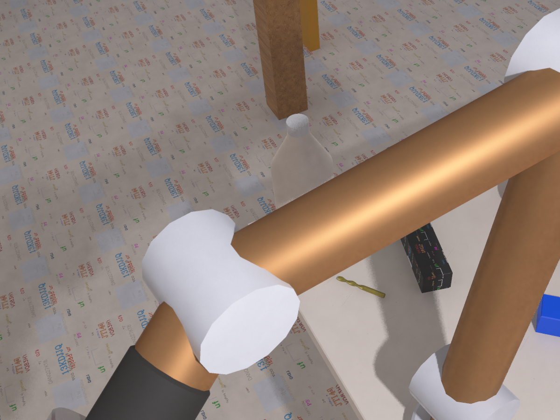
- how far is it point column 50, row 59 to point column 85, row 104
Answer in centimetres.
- 40.3cm
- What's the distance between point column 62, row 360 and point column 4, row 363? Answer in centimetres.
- 16.5cm
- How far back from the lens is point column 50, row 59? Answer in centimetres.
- 294.9cm
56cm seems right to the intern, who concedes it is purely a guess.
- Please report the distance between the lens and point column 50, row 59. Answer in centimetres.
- 294.9cm
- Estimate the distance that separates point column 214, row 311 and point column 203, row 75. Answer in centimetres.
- 237.3cm
